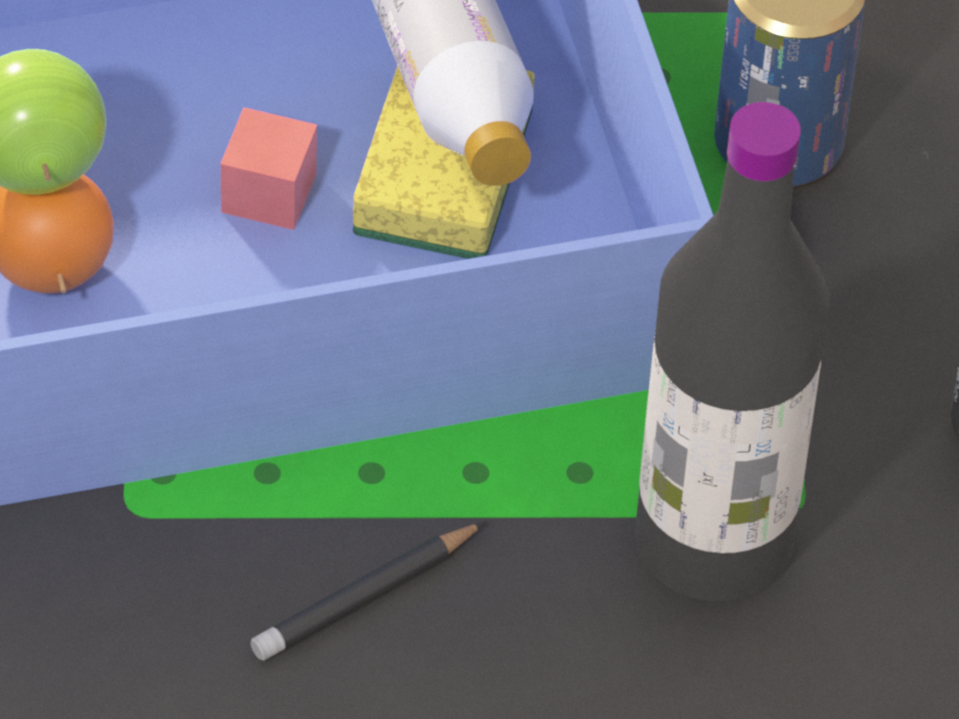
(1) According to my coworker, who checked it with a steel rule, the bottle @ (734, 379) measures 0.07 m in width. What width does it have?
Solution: 0.07 m
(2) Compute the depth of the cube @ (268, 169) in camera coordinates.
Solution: about 2.22 m
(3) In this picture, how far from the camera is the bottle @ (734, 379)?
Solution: about 2 m
